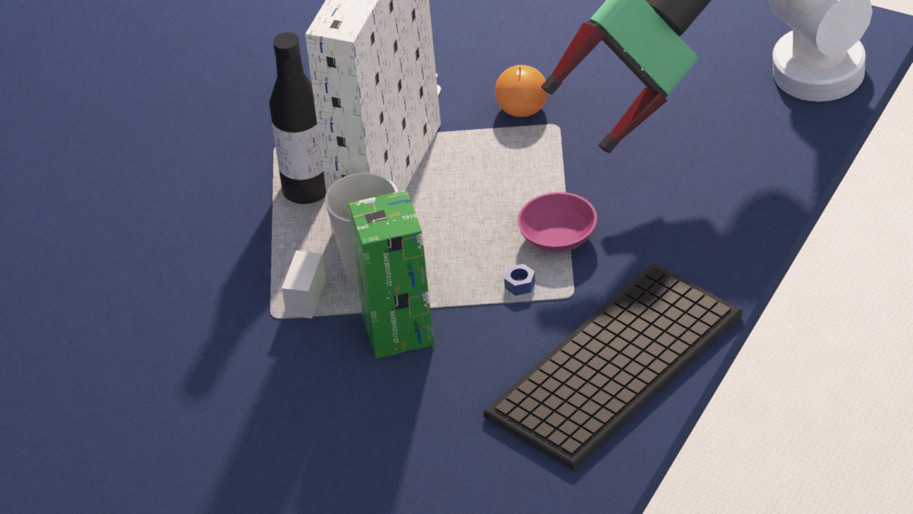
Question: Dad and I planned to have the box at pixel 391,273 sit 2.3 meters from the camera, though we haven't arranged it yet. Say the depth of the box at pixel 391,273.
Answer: about 3.2 meters

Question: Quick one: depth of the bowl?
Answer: about 3.5 meters

